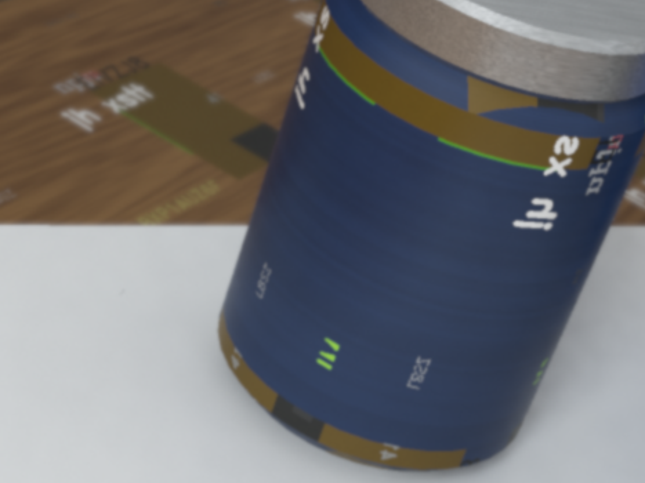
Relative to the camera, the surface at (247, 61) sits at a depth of 127.5 centimeters.
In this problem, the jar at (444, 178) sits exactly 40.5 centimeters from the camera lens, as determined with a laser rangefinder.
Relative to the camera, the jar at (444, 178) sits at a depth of 40.5 centimeters.
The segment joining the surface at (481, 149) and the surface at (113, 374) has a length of 11.9 centimeters.
